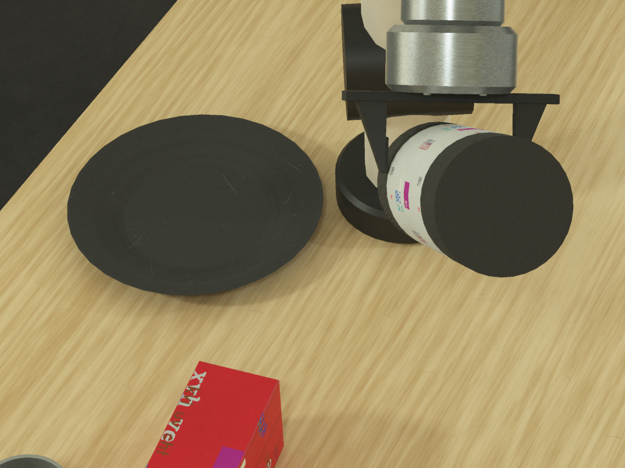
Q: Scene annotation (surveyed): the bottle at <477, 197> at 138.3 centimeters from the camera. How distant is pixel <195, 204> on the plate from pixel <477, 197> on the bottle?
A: 87.6 centimeters
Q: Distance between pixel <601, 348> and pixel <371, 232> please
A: 27.9 centimeters
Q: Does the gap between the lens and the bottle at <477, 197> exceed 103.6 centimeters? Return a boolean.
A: True
